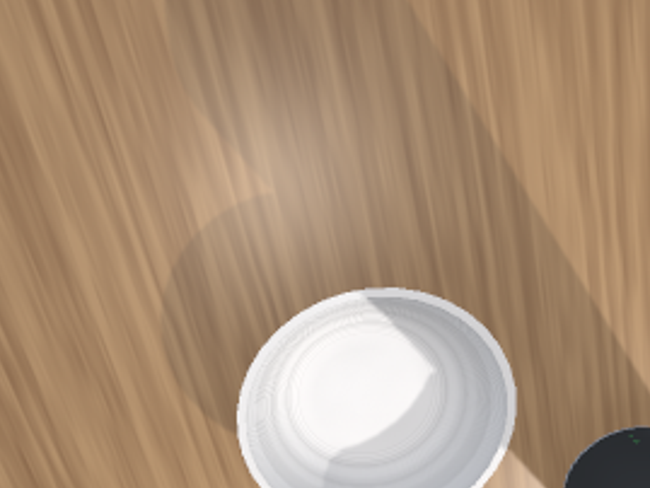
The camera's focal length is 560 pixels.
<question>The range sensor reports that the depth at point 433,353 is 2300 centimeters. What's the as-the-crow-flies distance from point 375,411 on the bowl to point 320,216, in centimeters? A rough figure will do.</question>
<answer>8 centimeters</answer>
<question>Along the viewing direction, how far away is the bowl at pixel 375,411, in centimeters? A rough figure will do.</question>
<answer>22 centimeters</answer>
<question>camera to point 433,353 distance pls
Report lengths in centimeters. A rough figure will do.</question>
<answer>Roughly 21 centimeters. The 2300 centimeters figure must have the wrong number or unit.</answer>
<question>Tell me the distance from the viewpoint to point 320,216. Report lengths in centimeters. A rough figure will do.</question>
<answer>20 centimeters</answer>
